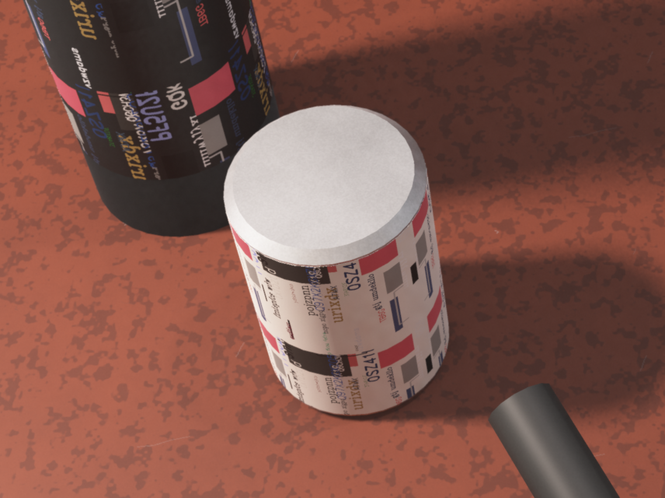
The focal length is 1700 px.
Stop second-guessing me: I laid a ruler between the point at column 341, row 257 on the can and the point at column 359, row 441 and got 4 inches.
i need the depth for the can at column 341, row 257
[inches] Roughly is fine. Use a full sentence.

The can at column 341, row 257 has a depth from the camera of 22 inches.

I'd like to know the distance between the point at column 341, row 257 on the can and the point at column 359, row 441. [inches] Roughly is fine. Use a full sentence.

The straight-line distance between the point at column 341, row 257 on the can and the point at column 359, row 441 is 4 inches.

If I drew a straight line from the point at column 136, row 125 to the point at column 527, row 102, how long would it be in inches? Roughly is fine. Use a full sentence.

As the crow flies, the point at column 136, row 125 to the point at column 527, row 102 is 7 inches.

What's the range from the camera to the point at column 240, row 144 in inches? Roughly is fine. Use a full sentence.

The depth at the point at column 240, row 144 is 26 inches.

